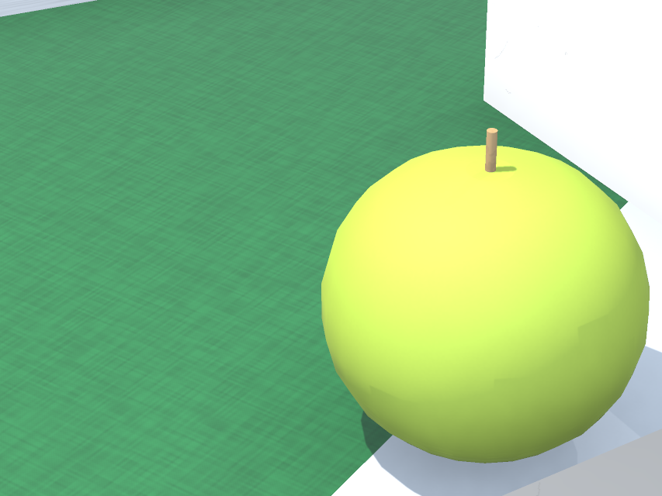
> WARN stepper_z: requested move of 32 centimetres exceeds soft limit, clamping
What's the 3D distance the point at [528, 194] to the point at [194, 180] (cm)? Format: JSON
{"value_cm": 17.7}
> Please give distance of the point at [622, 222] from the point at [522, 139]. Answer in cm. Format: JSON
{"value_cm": 16.8}
